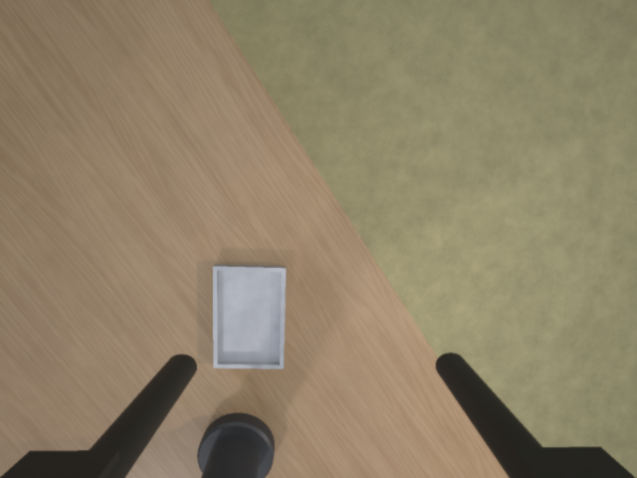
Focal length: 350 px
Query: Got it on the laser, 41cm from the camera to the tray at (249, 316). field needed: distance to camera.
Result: 41cm
